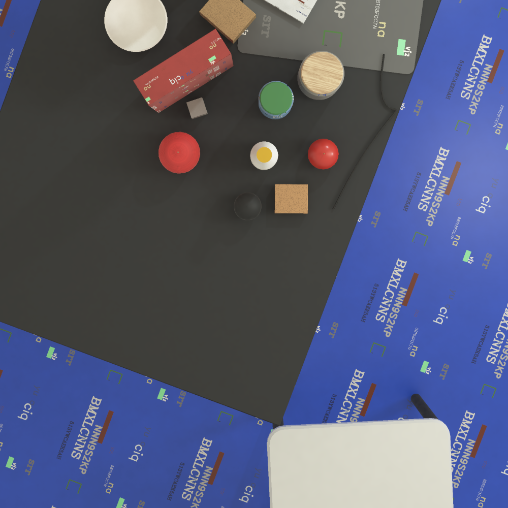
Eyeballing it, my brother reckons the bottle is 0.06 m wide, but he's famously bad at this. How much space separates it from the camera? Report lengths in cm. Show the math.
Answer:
True span ~ 5.3 cm
Edge pixels: (250, 155), (277, 155)
Span in pixels = 277 - 250 = 27 px
Focal length ~ 1400 px
Depth = focal length * true span / span in pixels = 1400 * 5.3 / 27 = 274.8 cm
